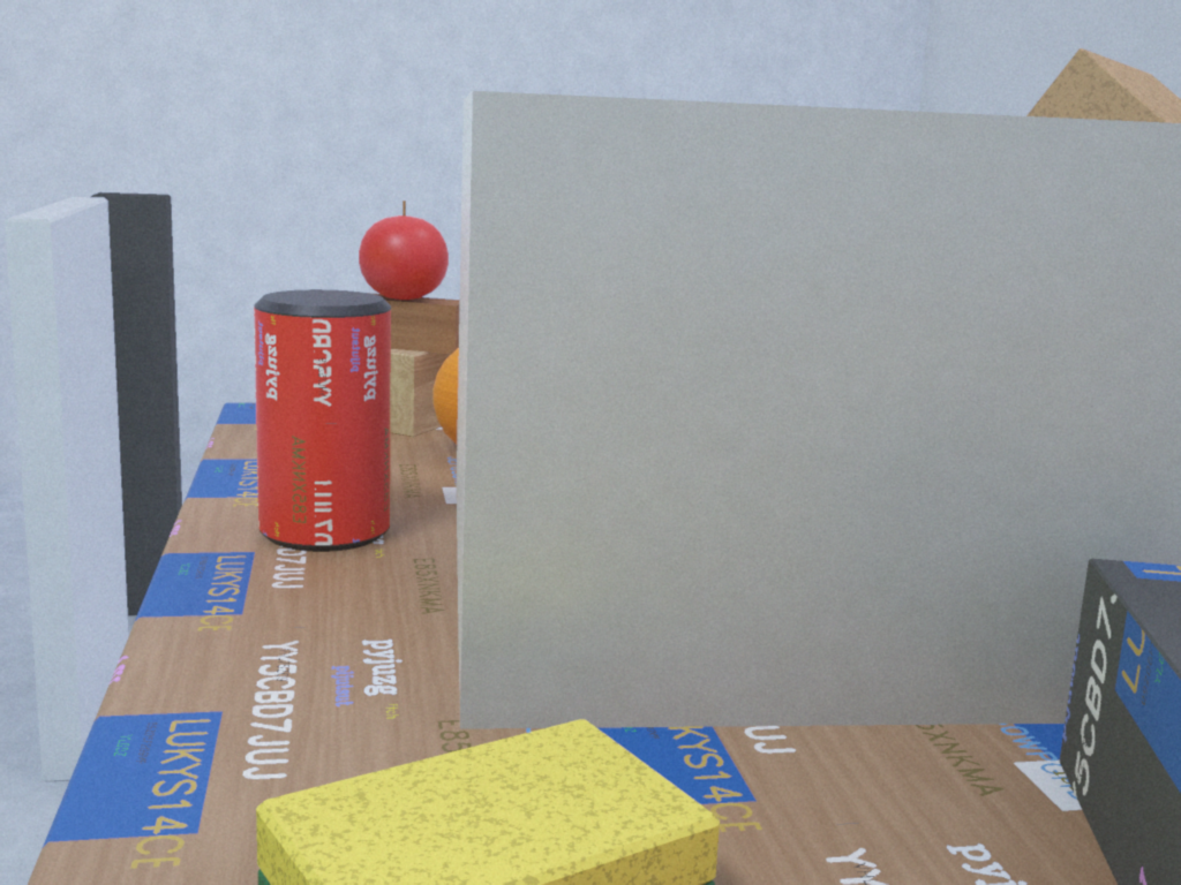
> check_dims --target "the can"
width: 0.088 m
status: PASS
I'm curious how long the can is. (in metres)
0.176 m
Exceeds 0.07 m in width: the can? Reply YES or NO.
YES
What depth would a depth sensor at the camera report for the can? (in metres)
0.84 m
